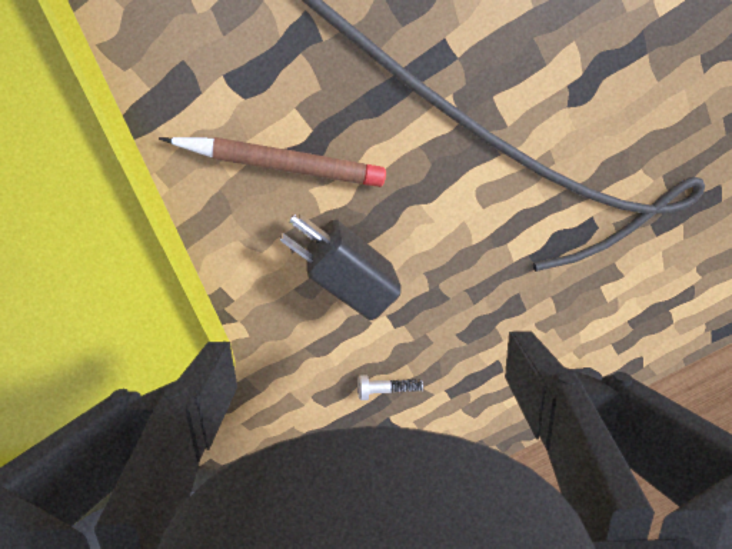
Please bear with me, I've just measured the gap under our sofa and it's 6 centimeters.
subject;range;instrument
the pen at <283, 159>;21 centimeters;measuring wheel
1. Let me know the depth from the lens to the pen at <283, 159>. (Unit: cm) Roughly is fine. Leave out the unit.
21
